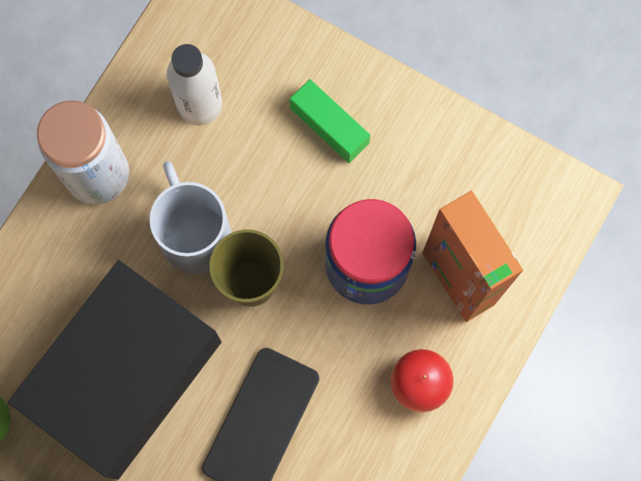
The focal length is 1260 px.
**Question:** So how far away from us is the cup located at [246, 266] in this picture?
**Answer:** About 52.1 in.

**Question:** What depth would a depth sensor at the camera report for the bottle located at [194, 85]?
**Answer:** About 49.4 in.

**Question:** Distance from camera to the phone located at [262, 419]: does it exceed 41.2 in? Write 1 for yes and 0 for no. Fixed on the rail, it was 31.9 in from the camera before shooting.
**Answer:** 0.

